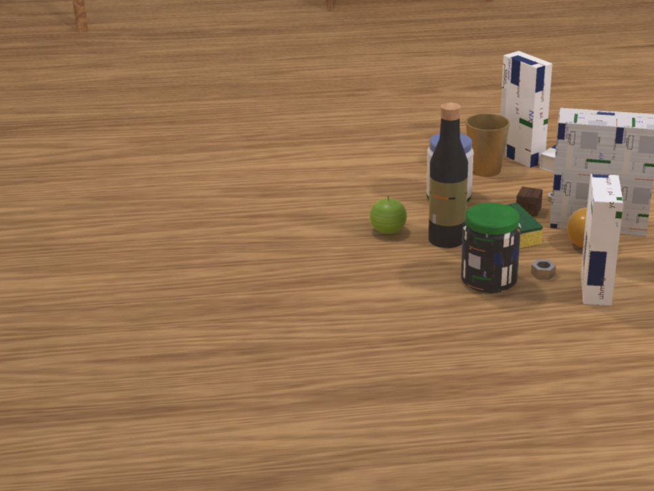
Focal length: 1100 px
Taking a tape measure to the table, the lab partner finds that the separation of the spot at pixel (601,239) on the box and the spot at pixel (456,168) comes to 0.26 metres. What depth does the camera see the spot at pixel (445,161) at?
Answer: Depth: 1.68 metres.
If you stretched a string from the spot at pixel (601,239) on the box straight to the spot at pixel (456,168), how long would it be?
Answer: It comes to 0.26 metres.
